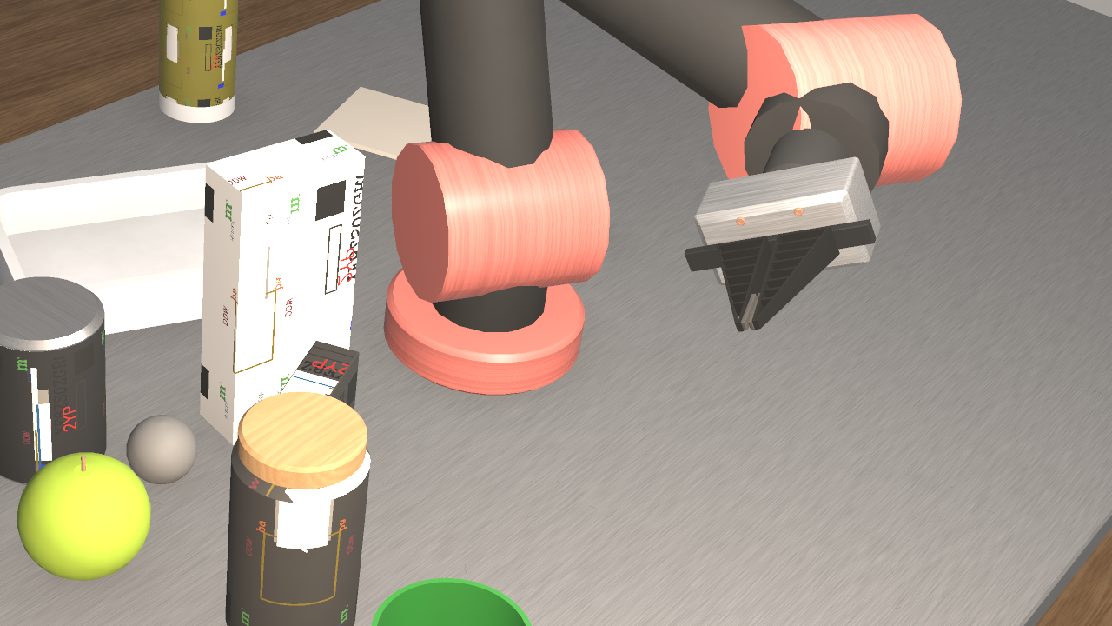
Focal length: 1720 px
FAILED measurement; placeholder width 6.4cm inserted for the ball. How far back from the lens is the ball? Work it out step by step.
Actual size ≈ 4.2 cm
Endpoints: (126, 449), (196, 449)
Apparent size = 196 − 126 = 70 px
Distance = focal length × actual size / apparent size = 1720 × 4.2 / 70 = 103.2 cm
